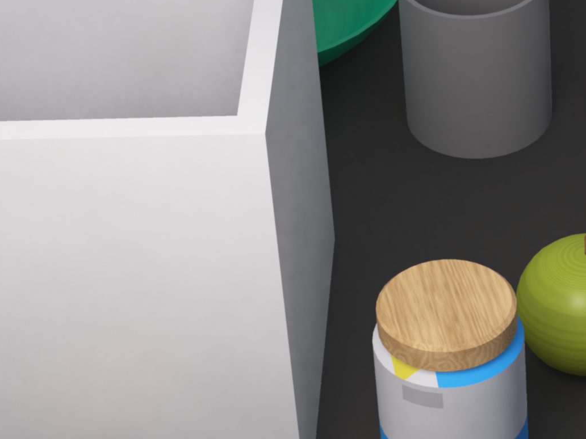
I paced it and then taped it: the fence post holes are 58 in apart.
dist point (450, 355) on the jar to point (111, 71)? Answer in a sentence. In the real scene, point (450, 355) on the jar and point (111, 71) are separated by 10 in, point to point.
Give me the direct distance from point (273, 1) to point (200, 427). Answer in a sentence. The segment joining point (273, 1) and point (200, 427) has a length of 8 in.
